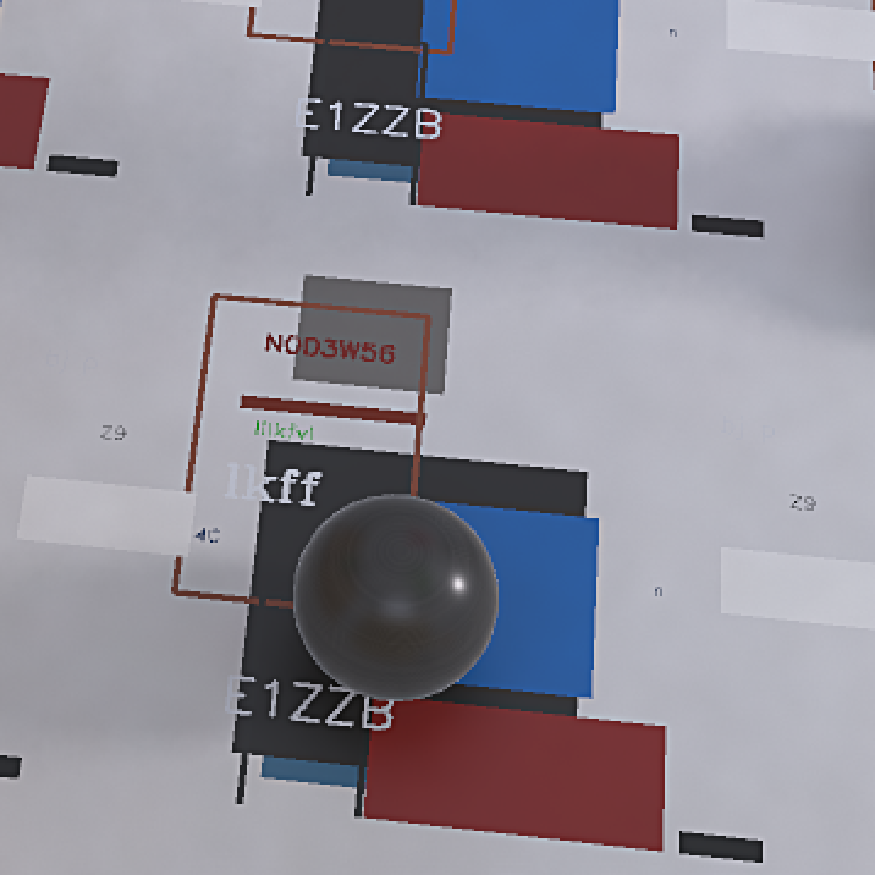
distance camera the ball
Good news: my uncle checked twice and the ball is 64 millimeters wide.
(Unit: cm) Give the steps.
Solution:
True size = 6.4 cm (your figure)
Edges: (294, 597), (497, 597)
Size in the image = 497 - 294 = 203 px
Focal length ≈ 2610 px
Distance from the camera = focal length × true size / size in the image = 2610 × 6.4 / 203 = 82.3 cm
